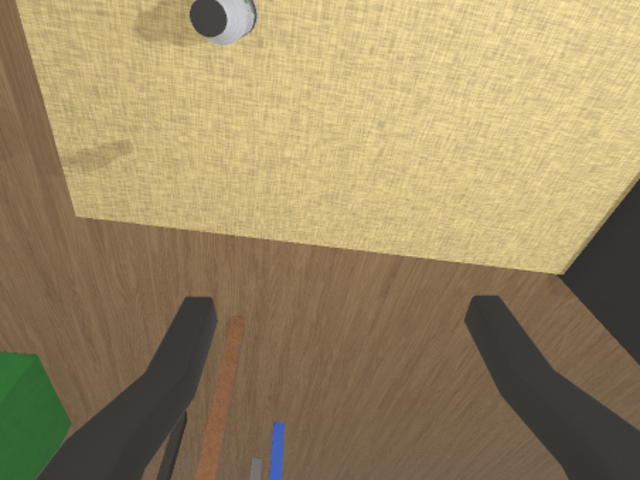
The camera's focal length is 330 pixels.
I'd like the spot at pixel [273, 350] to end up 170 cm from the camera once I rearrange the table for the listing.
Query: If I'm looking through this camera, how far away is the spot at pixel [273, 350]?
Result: 204.4 cm
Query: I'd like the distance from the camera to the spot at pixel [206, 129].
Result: 50.5 cm
